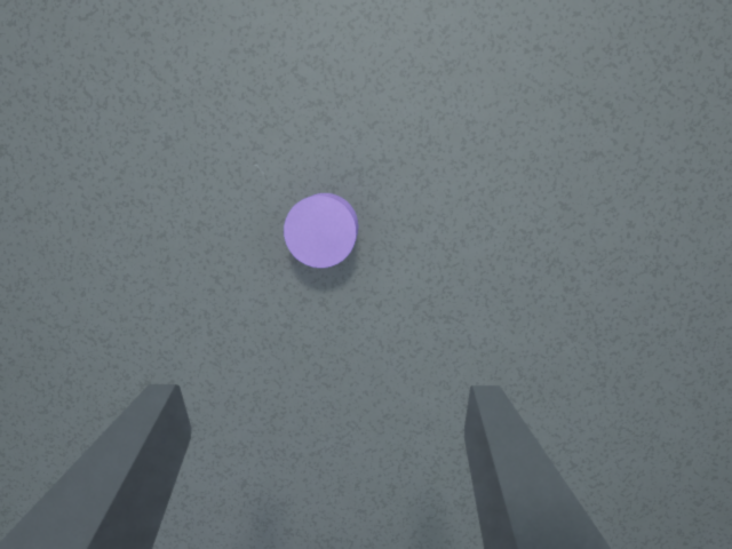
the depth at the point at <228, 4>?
about 21.2 cm
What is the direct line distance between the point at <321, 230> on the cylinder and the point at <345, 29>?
about 8.9 cm
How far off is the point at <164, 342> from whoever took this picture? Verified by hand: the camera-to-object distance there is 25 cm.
25 cm
